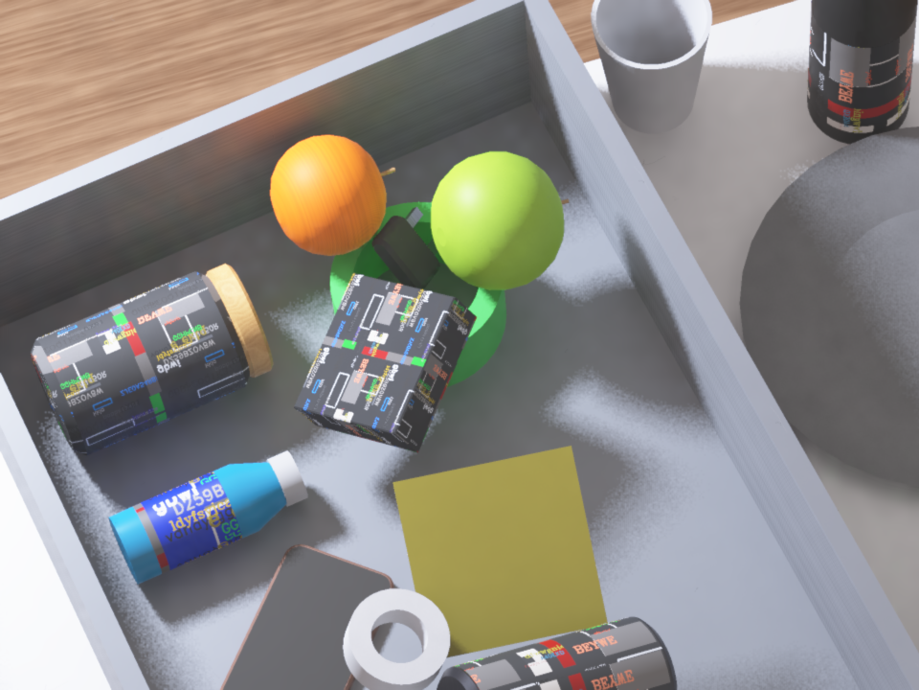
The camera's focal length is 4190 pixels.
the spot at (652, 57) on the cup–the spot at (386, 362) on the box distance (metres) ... 0.31
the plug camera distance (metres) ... 2.48
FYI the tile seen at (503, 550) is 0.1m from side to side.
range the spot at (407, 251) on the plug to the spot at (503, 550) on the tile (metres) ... 0.22
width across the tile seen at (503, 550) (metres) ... 0.1
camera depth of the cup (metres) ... 2.55
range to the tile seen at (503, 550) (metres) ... 2.3
